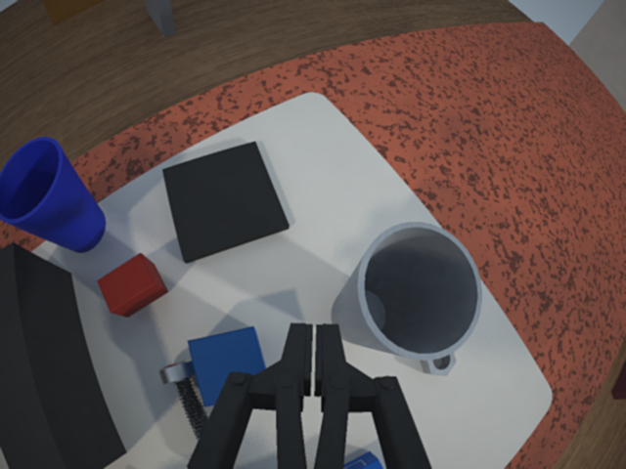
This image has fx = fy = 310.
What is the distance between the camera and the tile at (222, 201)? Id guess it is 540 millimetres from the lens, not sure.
250 millimetres

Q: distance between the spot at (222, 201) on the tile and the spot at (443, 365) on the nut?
229 millimetres

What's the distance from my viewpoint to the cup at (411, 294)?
203 millimetres

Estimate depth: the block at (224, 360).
176 millimetres

